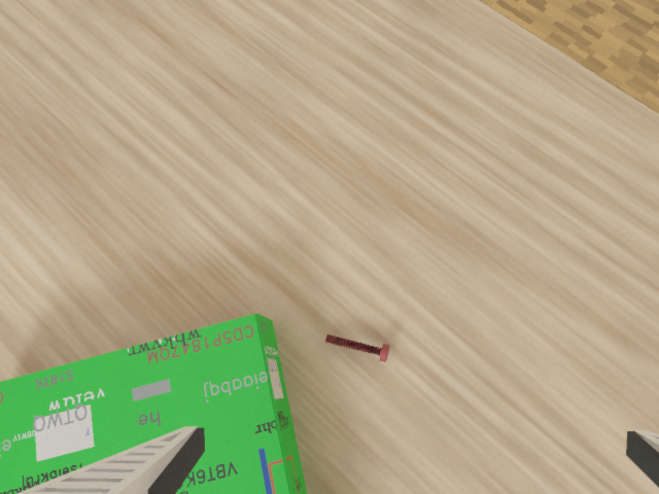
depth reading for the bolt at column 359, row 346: 8.4 inches
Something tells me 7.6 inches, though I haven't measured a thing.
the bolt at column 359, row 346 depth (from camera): 8.4 inches
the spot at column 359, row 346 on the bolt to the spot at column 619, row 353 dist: 4.3 inches
